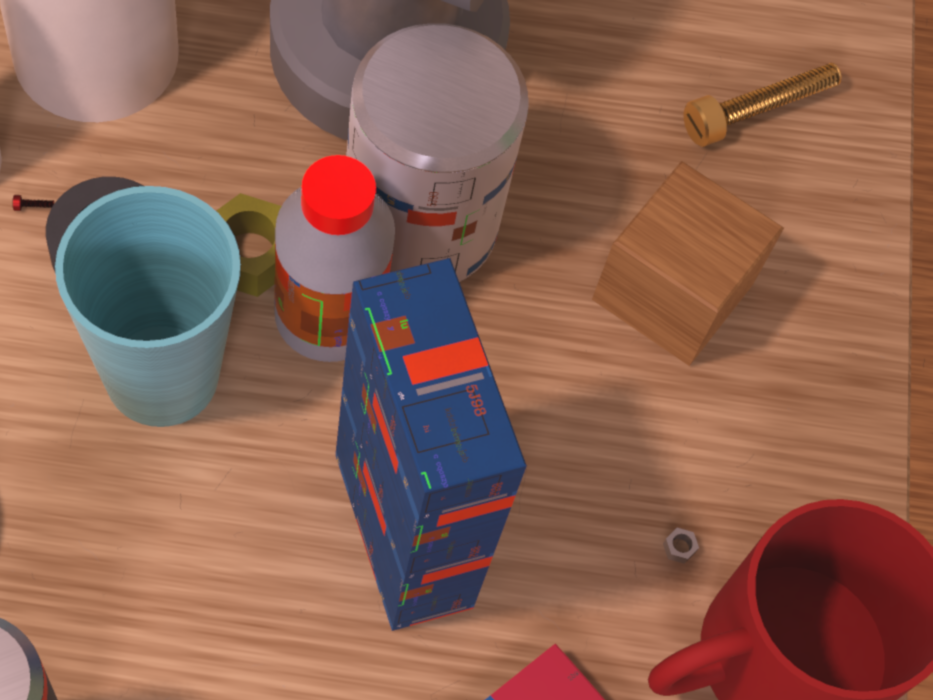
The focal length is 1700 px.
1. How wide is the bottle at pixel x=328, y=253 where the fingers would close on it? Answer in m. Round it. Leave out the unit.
0.05
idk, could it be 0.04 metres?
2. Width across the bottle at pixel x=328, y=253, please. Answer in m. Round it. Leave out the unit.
0.05
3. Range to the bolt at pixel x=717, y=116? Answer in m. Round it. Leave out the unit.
0.81
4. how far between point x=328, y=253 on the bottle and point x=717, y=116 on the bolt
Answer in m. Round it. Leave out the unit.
0.23
